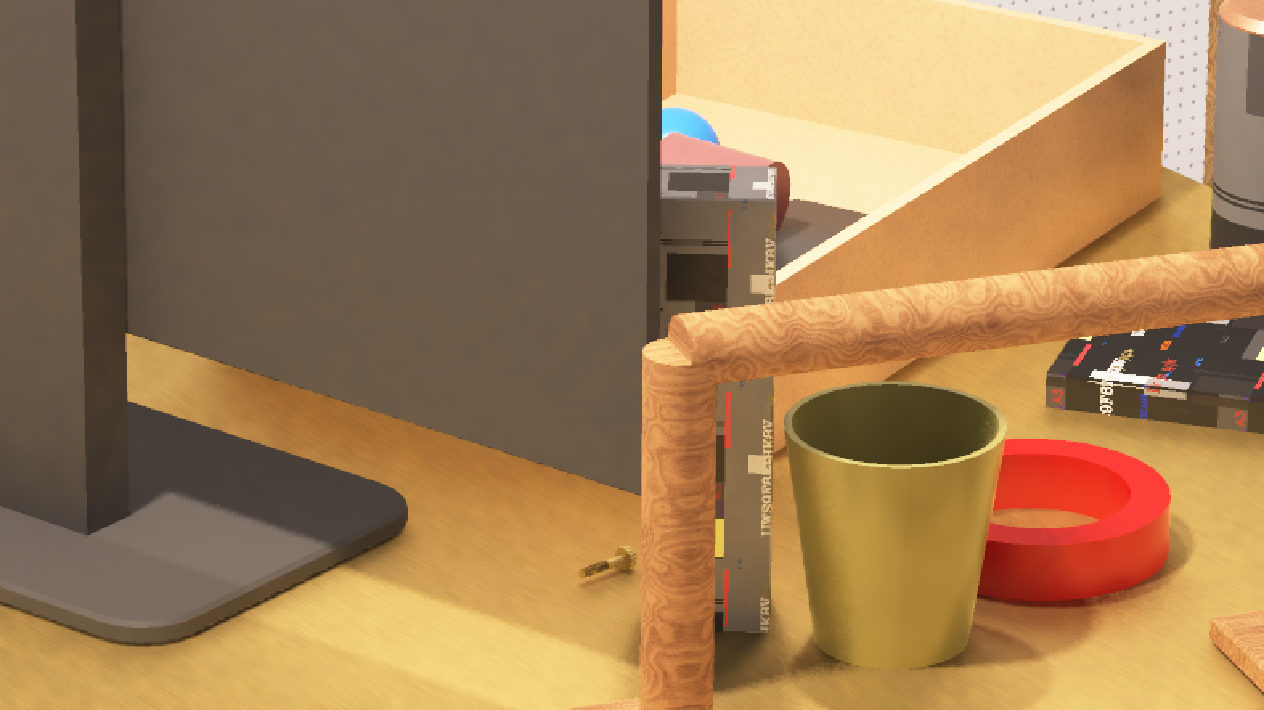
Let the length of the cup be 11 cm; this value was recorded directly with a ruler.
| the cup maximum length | 11 cm |
